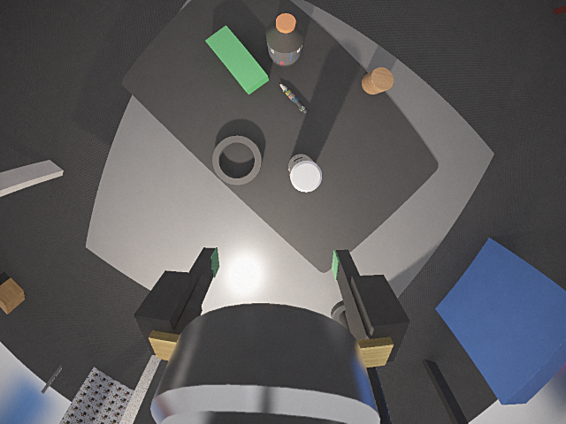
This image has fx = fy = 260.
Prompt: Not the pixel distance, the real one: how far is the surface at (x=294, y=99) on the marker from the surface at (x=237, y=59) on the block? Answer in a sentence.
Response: The distance from the surface at (x=294, y=99) on the marker to the surface at (x=237, y=59) on the block is 14.1 cm.

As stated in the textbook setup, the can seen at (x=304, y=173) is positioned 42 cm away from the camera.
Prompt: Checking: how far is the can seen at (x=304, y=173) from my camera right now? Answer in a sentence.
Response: Along the camera's viewing axis, the can seen at (x=304, y=173) is 42 cm out.

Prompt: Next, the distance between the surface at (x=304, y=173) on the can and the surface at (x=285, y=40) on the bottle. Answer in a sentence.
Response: The Euclidean distance from the surface at (x=304, y=173) on the can to the surface at (x=285, y=40) on the bottle measures 22.5 cm.

